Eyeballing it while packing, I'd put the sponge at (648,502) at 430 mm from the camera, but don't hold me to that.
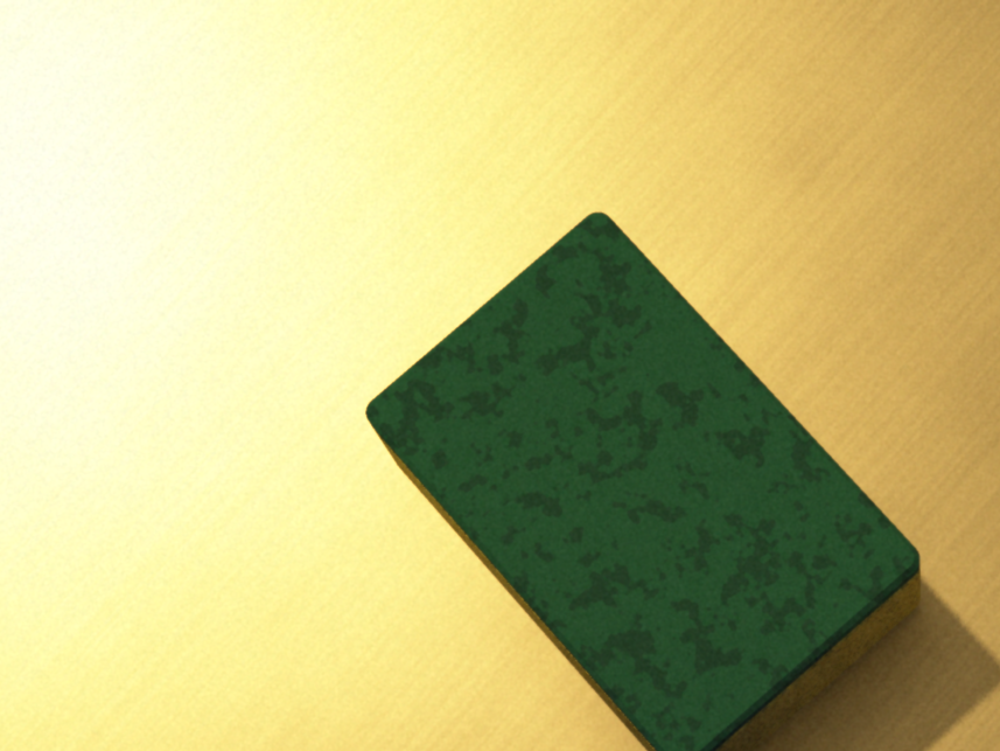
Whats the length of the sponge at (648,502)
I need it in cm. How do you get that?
Distance from the camera ≈ 59.5 cm
Edge pixels: (481, 306), (818, 692)
Apparent size = sqrt((818 - 481)^2 + (692 - 306)^2) = 512 px
Focal length ≈ 3290 px
Real size = distance from the camera * apparent size / focal length = 59.5 * 512 / 3290 = 9.3 cm
